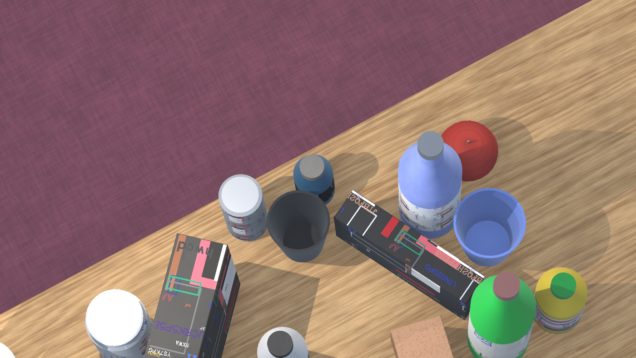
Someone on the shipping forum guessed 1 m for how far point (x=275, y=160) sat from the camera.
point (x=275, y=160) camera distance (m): 3.76
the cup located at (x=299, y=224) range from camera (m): 3.01
